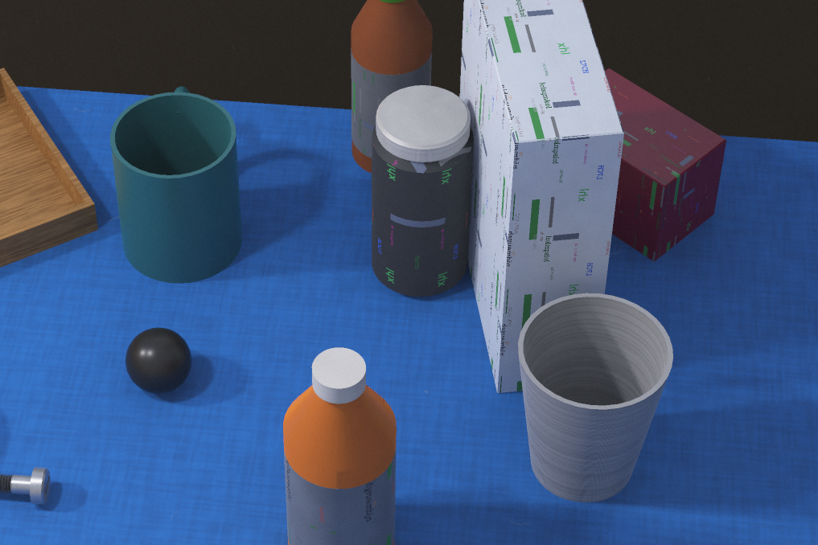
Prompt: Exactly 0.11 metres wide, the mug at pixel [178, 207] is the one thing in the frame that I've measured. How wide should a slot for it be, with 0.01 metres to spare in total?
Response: 0.12 metres.

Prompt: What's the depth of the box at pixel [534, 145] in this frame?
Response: 1.66 metres.

